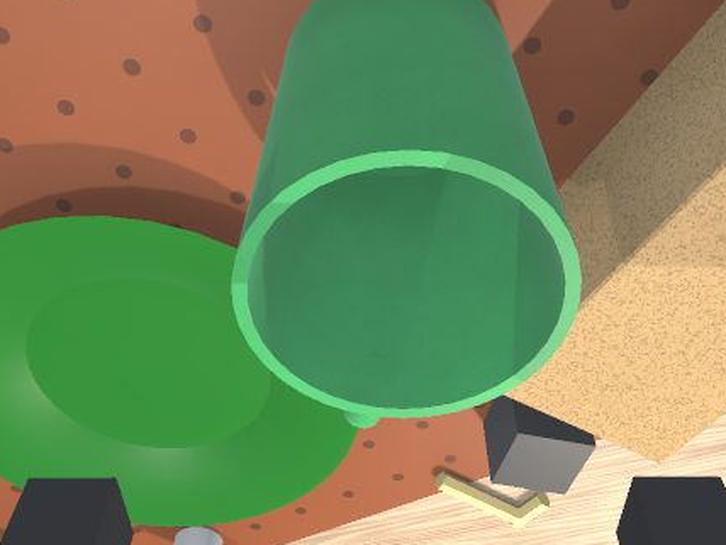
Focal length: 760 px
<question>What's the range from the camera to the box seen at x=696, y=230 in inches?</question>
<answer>7.6</answer>
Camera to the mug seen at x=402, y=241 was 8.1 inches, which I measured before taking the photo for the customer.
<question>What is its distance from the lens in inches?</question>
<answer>8.1</answer>
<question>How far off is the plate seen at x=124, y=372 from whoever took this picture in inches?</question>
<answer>11.3</answer>
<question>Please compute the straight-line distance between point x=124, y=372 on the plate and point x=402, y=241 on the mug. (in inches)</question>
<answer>5.4</answer>
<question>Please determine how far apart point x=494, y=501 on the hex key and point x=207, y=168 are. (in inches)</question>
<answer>7.6</answer>
